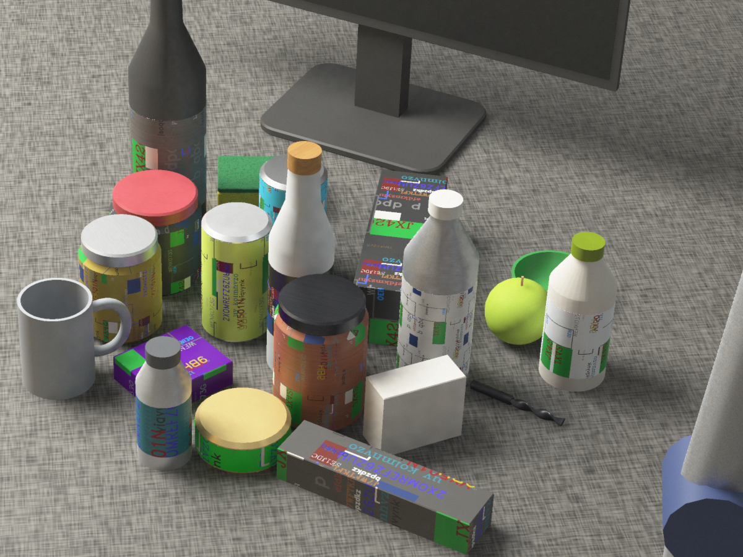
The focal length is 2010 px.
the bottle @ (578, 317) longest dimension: 16 cm
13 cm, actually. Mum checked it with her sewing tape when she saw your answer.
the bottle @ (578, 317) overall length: 13 cm
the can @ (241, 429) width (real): 7 cm
